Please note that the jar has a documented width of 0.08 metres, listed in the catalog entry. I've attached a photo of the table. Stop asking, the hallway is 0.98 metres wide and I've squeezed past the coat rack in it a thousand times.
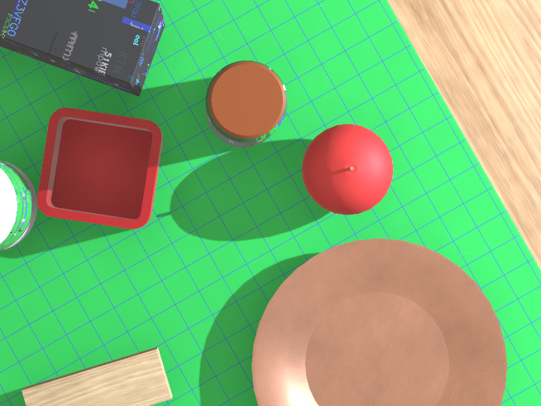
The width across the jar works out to 0.08 metres.
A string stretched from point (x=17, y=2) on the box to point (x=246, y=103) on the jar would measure 0.23 metres.
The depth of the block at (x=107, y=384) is 1.7 metres.
